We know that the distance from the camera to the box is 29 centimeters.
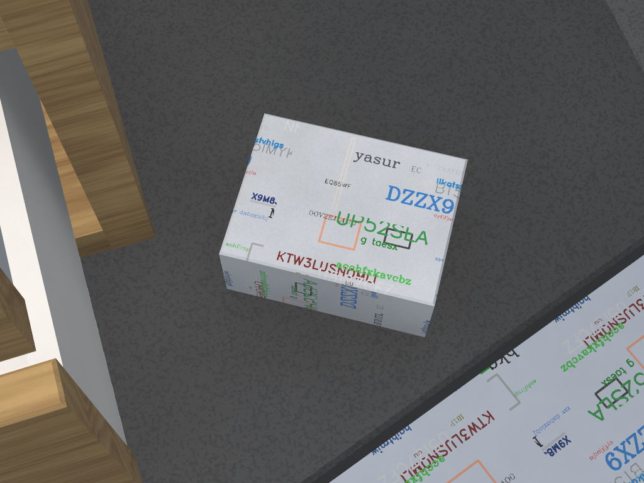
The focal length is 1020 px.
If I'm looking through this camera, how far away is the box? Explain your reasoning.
Depth ~ 29.0 cm (given)
There's nothing to calculate: the depth is 29.0 cm.
